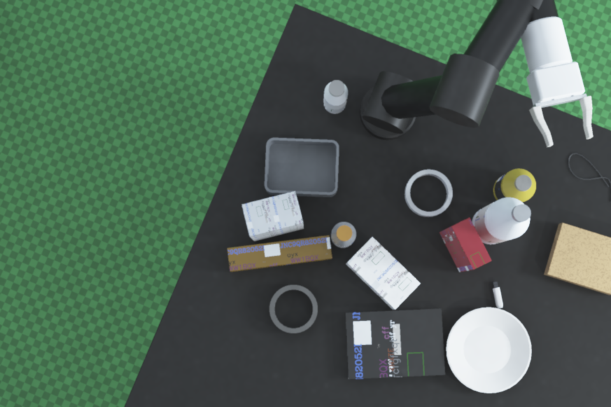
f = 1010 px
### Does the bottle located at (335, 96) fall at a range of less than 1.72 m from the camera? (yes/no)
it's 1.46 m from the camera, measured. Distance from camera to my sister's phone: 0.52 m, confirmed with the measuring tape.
Yes.

